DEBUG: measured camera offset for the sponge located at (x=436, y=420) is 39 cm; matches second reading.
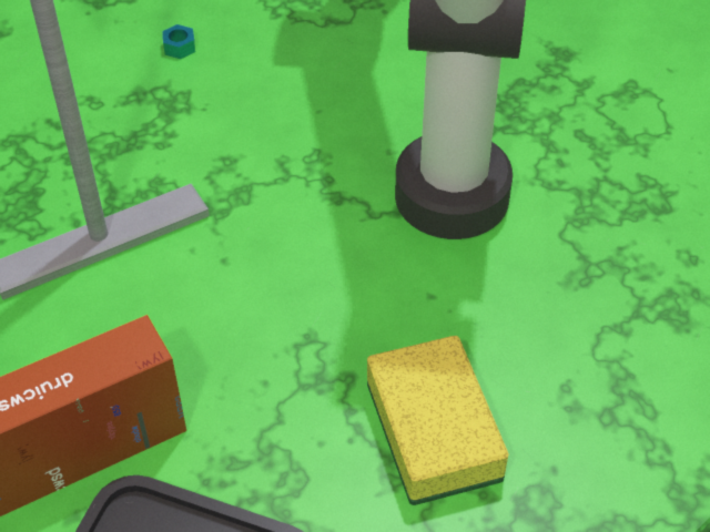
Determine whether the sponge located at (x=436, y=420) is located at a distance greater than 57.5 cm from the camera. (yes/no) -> no
